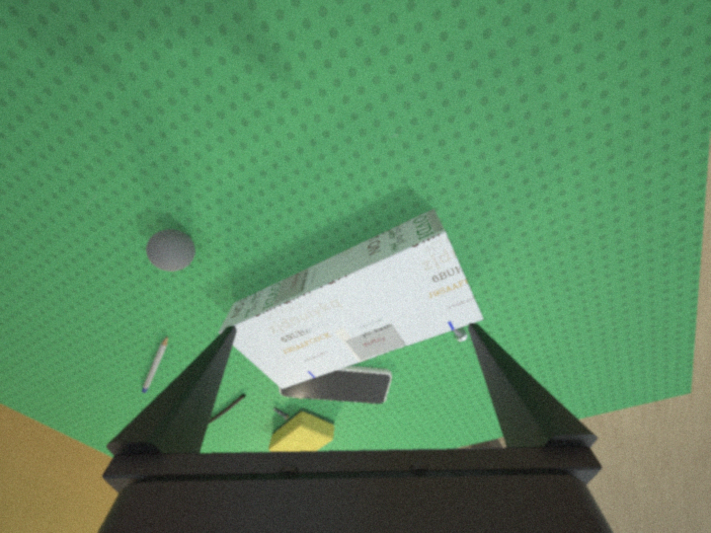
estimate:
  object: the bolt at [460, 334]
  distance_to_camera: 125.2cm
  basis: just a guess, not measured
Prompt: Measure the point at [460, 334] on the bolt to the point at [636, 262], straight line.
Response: 18.8cm

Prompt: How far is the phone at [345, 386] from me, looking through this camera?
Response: 41.8cm

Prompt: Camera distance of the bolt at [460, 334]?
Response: 35.3cm

